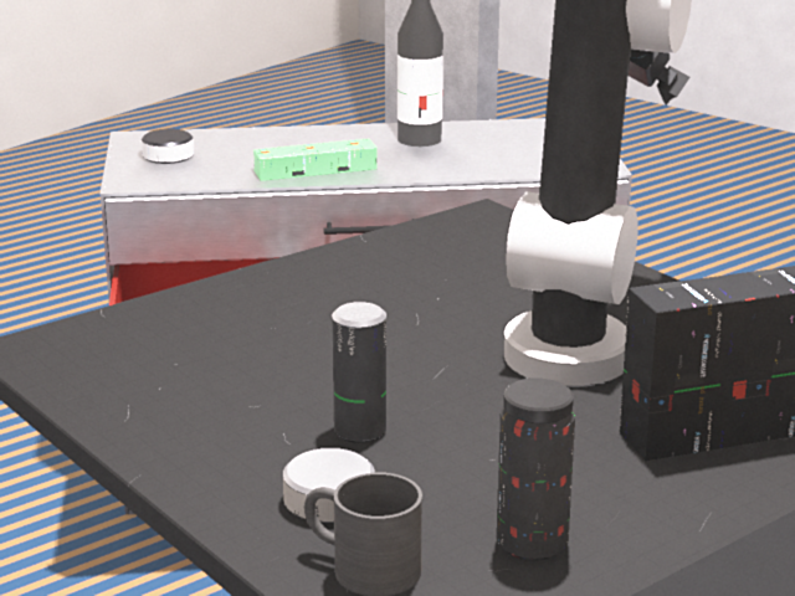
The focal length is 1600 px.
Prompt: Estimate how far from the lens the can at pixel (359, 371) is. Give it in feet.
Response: 5.1

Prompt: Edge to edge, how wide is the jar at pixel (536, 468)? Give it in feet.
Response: 0.2

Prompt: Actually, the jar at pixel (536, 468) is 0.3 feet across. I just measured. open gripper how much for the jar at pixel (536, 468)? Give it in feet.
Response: 0.3

